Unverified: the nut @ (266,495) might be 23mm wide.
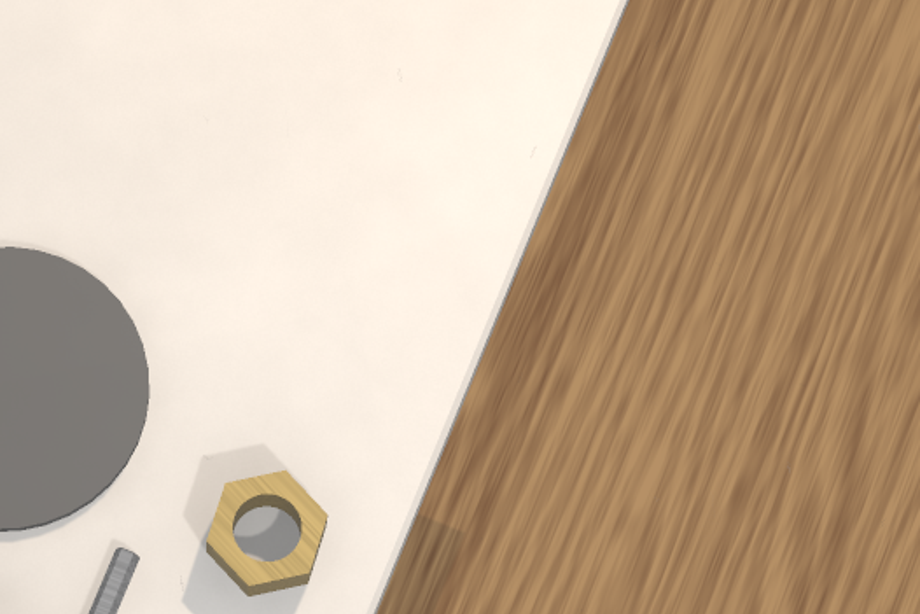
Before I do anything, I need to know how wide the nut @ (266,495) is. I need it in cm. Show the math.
Distance from the camera ≈ 95.6 cm
Endpoints: (214, 516), (317, 549)
Size in the image = √((317 - 214)² + (549 - 516)²) = 108 px
Focal length ≈ 3220 px
Physical size = distance from the camera · size in the image / focal length = 95.6 · 108 / 3220 = 3.2 cm
